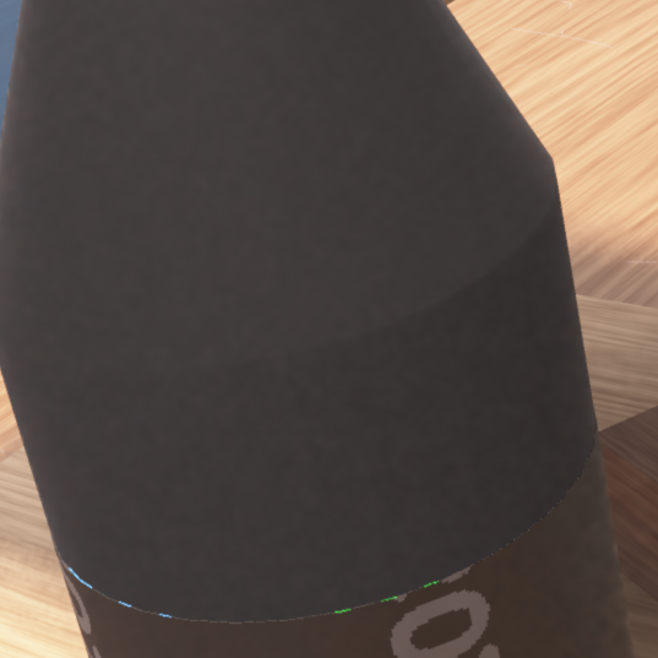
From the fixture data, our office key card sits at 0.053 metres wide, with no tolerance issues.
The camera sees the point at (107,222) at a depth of 0.233 metres.
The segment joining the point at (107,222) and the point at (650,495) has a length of 0.244 metres.
